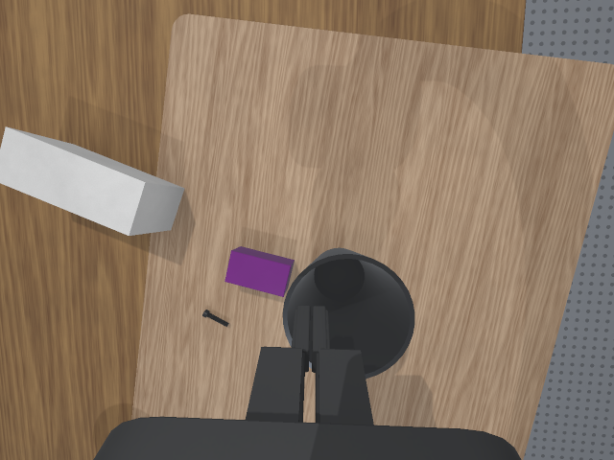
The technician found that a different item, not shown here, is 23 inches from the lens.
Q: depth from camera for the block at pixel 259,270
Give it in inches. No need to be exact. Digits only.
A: 9
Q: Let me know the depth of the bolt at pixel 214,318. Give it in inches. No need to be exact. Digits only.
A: 10
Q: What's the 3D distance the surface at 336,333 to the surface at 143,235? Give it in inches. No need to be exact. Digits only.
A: 9
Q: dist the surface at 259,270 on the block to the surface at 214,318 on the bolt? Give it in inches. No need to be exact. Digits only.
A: 3
